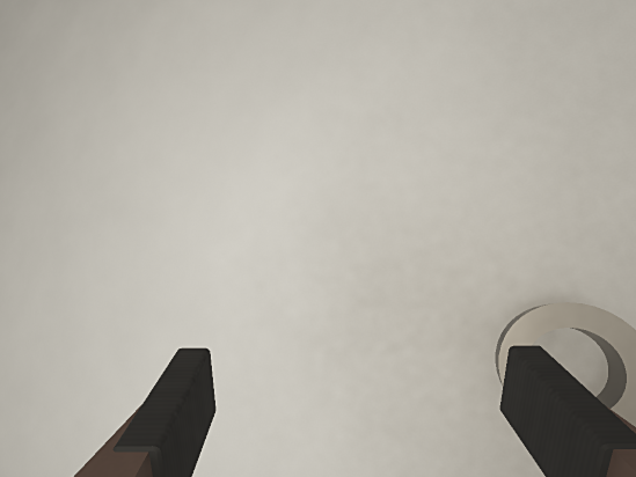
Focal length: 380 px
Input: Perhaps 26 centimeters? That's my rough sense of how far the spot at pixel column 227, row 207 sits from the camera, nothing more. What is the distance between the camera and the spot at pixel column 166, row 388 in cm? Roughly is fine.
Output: 8
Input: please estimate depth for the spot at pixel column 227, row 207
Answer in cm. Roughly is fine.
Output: 24
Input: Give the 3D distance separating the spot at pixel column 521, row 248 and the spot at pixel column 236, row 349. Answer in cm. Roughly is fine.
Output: 16
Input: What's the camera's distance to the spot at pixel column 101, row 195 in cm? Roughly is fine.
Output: 28
